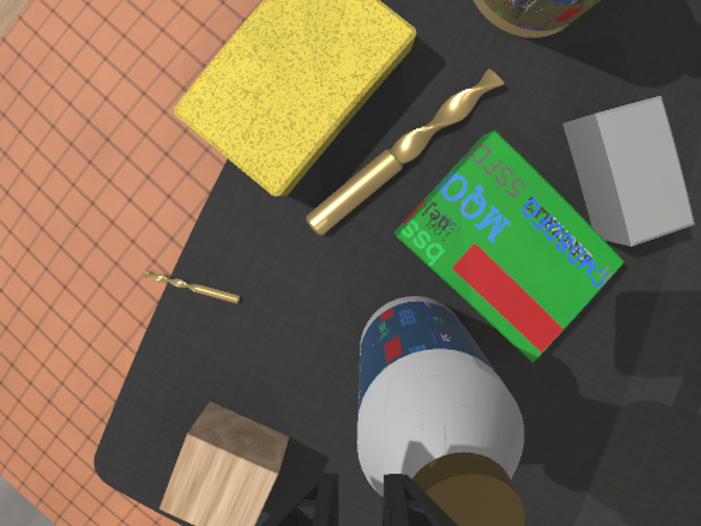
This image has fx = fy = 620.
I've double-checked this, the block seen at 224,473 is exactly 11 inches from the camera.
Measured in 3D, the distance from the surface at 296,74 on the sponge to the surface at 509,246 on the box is 4.9 inches.
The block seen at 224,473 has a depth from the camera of 11 inches.
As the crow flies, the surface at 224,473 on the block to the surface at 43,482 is 5.8 inches.
